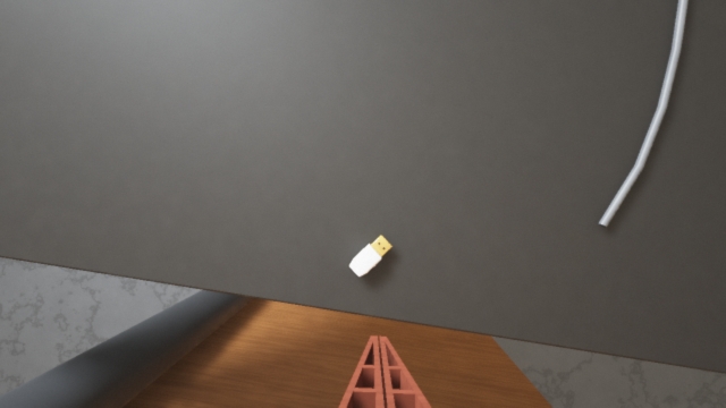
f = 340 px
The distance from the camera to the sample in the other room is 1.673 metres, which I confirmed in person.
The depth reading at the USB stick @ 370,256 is 0.265 metres.
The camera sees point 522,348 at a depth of 1.072 metres.
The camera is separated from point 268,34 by 0.275 metres.
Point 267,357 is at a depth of 0.683 metres.
